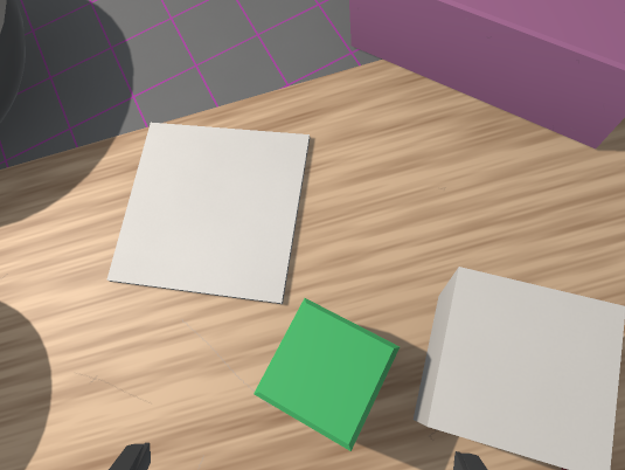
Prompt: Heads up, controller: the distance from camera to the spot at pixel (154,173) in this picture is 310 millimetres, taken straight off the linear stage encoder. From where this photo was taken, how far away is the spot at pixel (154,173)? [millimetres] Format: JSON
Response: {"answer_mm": 310}

